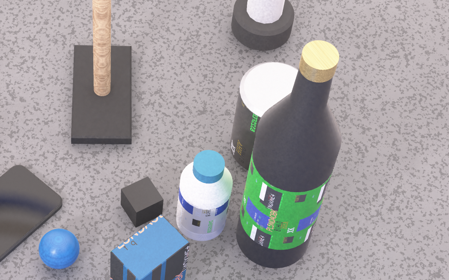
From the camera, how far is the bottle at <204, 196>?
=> Along the camera's viewing axis, the bottle at <204, 196> is 103.6 cm out.
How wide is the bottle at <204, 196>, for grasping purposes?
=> In reality, the bottle at <204, 196> is 5 cm wide.
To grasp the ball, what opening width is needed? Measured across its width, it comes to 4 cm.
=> The width across the ball works out to 4 cm.
